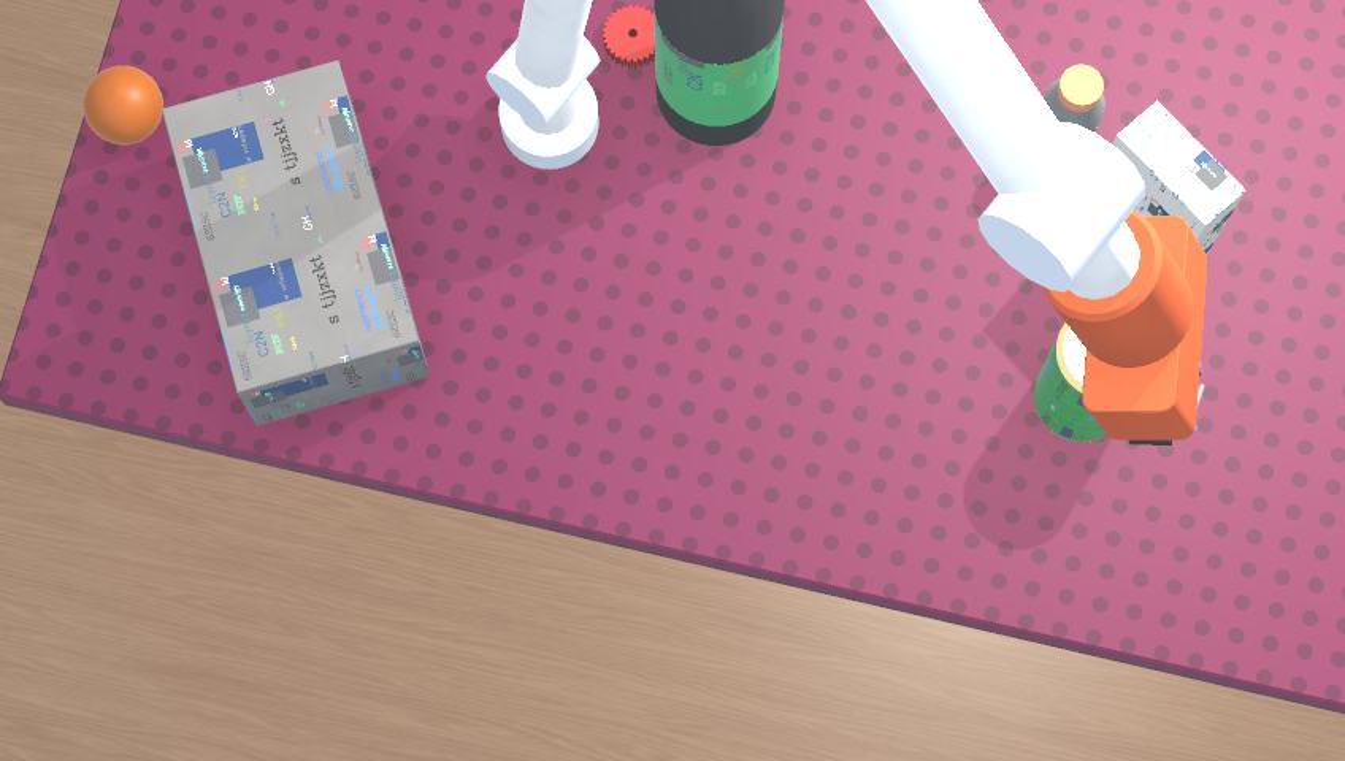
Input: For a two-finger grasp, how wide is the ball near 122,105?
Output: The width of the ball near 122,105 is 0.06m.
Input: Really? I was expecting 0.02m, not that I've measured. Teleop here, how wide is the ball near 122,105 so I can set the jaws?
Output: The span of the ball near 122,105 from edge to edge is 0.06m.
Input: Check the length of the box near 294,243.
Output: The span of the box near 294,243 along its longest direction is 0.23m.
